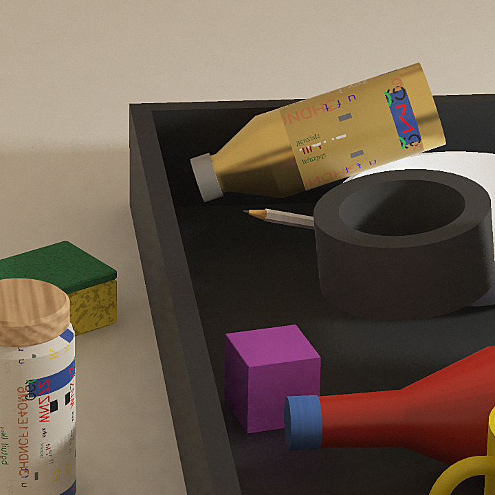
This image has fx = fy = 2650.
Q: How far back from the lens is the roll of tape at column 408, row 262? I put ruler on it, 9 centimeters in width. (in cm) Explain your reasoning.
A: Real size ~ 9.0 cm (given)
Edge pixels: (316, 250), (492, 239)
Size in the image = sqrt((492 - 316)**2 + (250 - 239)**2) = 176 px
Distance = focal length * real size / size in the image = 2650 * 9.0 / 176 = 135.5 cm
